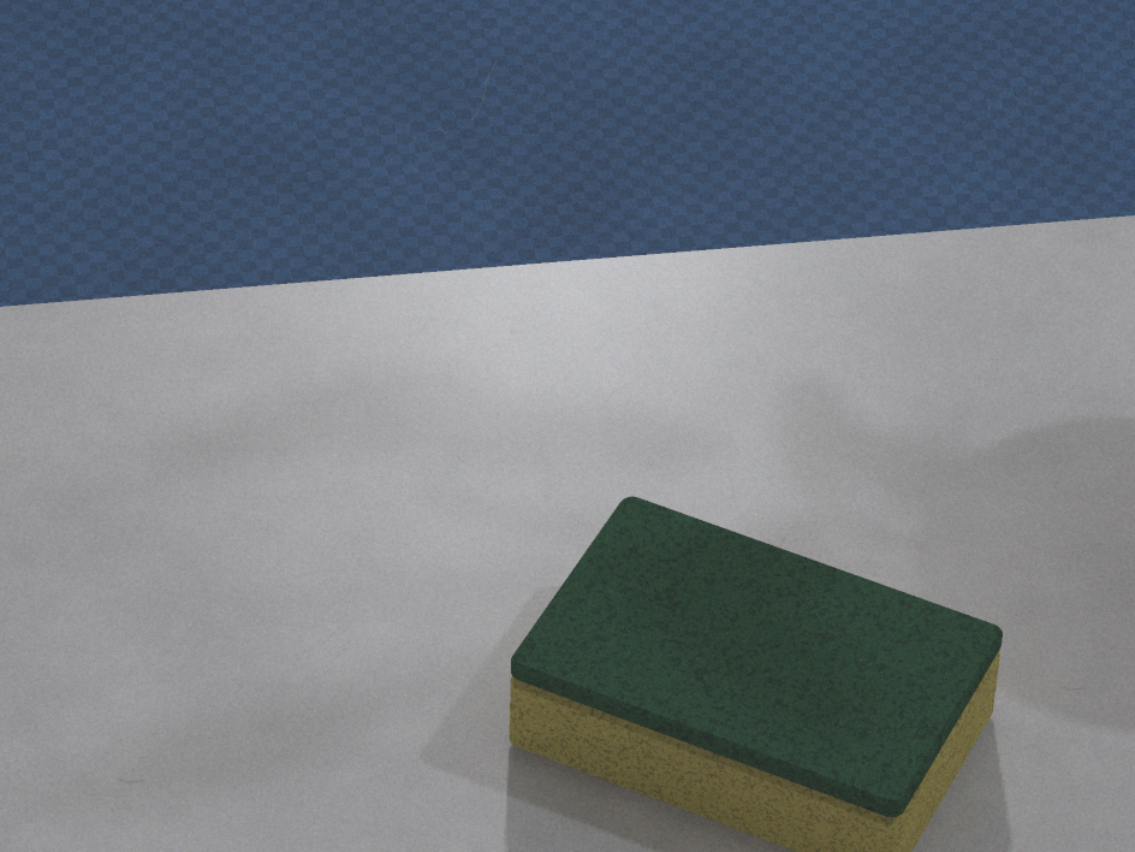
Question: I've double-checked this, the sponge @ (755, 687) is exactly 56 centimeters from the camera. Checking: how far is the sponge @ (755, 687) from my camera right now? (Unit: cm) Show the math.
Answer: Depth ≈ 56.0 cm (as stated)
Answer: 56.0 cm
